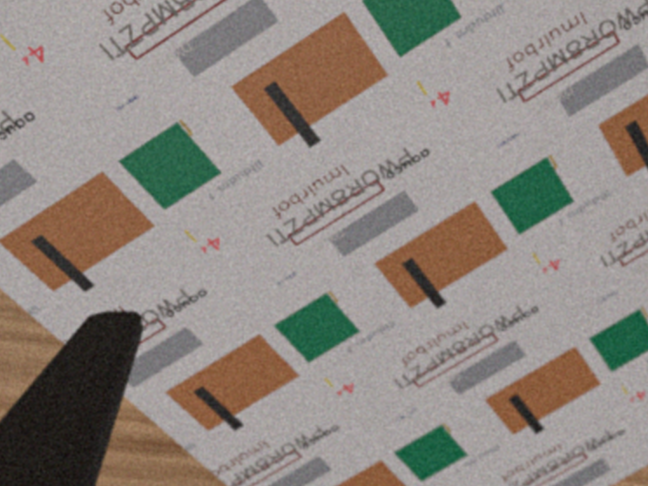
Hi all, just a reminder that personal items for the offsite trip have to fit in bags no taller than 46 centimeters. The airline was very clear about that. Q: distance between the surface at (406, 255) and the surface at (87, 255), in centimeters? About 7.1 centimeters apart.
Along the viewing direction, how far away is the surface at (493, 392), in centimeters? 29.8 centimeters from the camera.
